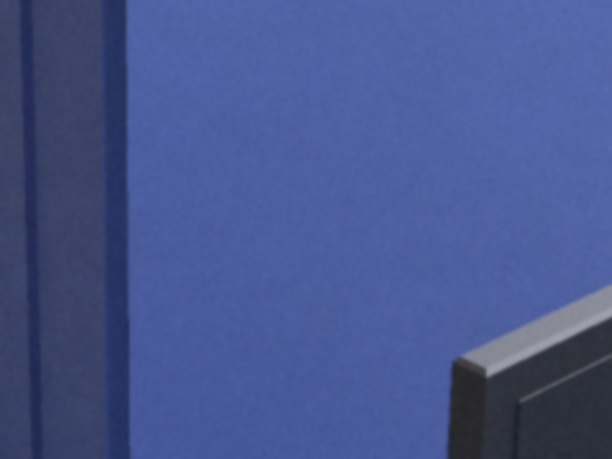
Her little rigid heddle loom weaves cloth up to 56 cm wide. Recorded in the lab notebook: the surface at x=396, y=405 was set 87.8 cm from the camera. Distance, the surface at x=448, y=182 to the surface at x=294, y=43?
It comes to 7.1 cm.
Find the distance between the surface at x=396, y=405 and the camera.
It's 87.8 cm away.
